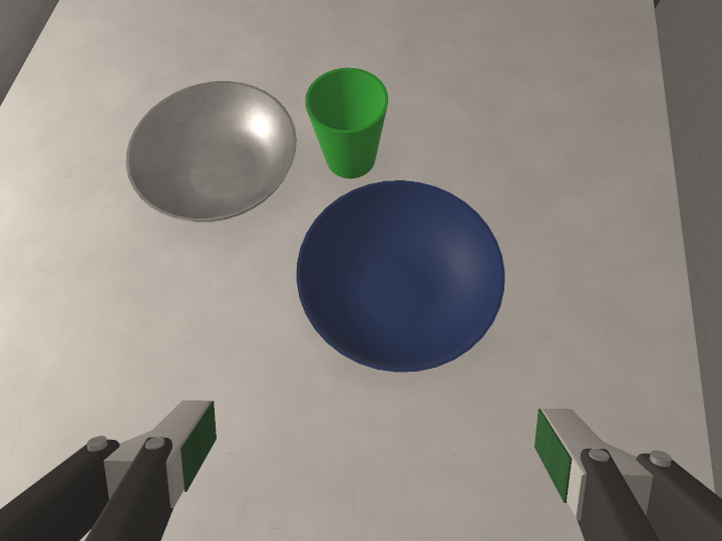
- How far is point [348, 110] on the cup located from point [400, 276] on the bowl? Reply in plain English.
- They're about 18.7 centimeters apart.
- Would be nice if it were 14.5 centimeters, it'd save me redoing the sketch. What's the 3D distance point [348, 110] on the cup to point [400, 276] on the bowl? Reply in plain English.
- approx 18.7 centimeters
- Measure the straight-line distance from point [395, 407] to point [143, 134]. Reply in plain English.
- approx 38.3 centimeters
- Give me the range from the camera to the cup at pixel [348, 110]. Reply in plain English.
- Somewhere near 51.1 centimeters.
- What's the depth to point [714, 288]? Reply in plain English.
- The depth is 77.9 centimeters.
